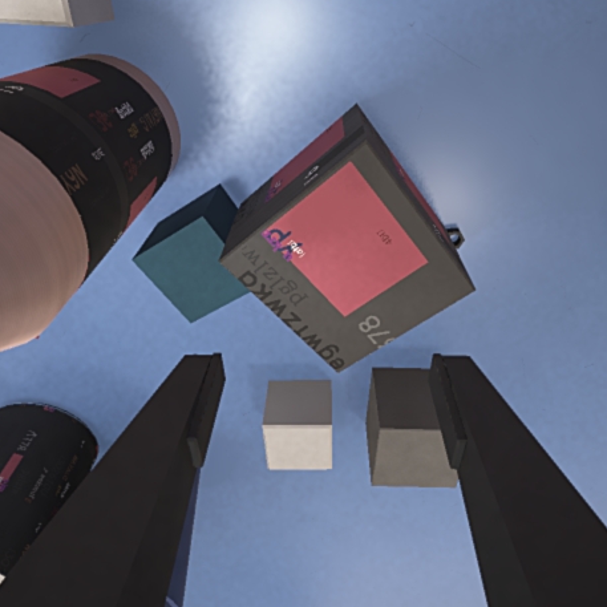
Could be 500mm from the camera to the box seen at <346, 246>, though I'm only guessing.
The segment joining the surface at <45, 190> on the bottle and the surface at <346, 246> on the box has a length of 99mm.
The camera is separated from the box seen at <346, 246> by 177mm.
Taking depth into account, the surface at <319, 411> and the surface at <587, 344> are 167mm apart.
